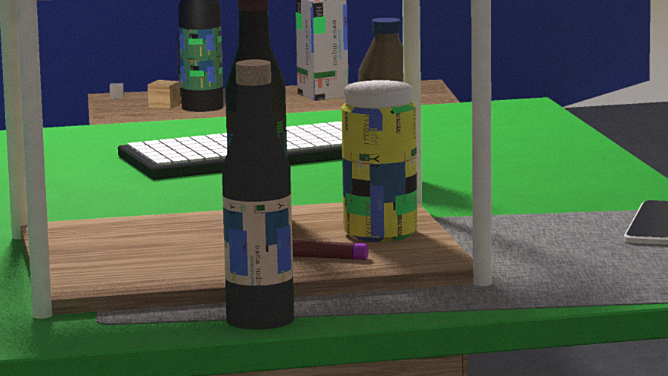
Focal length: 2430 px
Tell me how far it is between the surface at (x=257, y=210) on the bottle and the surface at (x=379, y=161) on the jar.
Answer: 0.26 meters
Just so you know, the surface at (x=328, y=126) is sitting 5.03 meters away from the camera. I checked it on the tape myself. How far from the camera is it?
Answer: 5.03 meters
